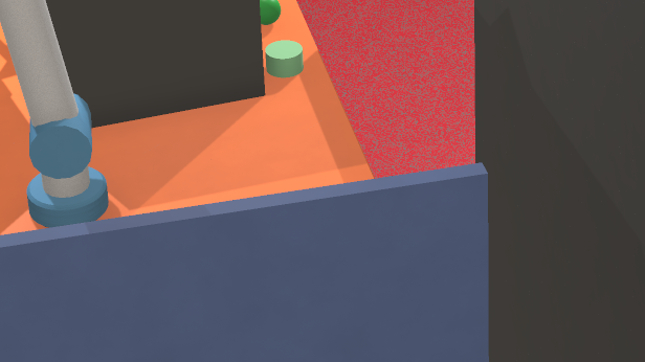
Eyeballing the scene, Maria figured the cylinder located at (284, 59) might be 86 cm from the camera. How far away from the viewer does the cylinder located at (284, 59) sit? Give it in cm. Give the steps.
Actual size: about 4.8 cm
Edges: (266, 59), (302, 57)
Size in pixels = sqrt((302 - 266)^2 + (59 - 57)^2) = 36 px
Focal length: about 1960 px
Distance = focal length * actual size / size in pixels = 1960 * 4.8 / 36 = 261.3 cm
